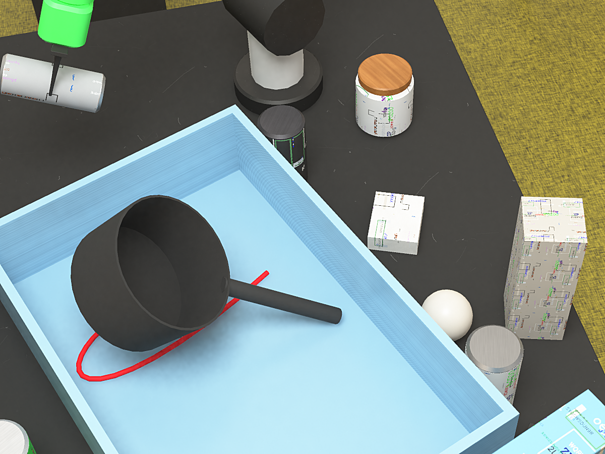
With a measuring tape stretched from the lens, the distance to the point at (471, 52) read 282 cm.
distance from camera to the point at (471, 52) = 282 cm
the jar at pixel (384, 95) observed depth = 157 cm
